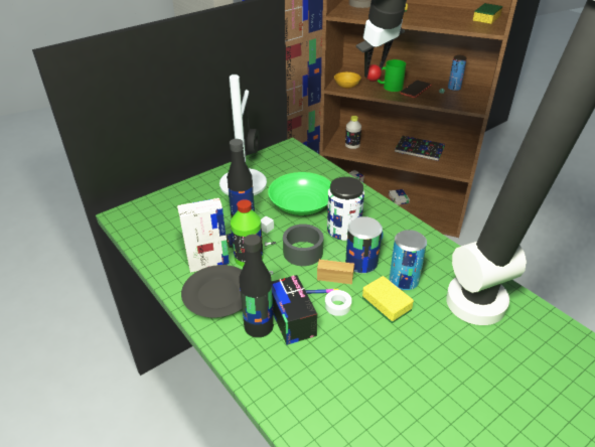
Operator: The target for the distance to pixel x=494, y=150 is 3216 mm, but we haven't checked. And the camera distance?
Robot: 3002 mm.
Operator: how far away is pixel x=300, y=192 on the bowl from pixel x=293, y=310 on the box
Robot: 481 mm.
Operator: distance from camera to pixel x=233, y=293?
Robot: 1139 mm.
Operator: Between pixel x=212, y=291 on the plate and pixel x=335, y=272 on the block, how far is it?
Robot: 269 mm.
